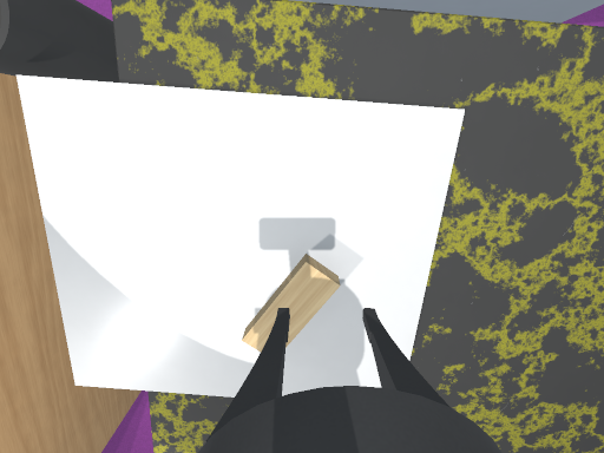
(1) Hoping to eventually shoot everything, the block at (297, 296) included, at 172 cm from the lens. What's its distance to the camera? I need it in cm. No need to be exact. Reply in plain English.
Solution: The range from the camera to the block at (297, 296) is 29 cm.
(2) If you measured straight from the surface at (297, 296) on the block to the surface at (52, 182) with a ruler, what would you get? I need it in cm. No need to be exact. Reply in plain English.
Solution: The straight-line distance between the surface at (297, 296) on the block and the surface at (52, 182) is 25 cm.
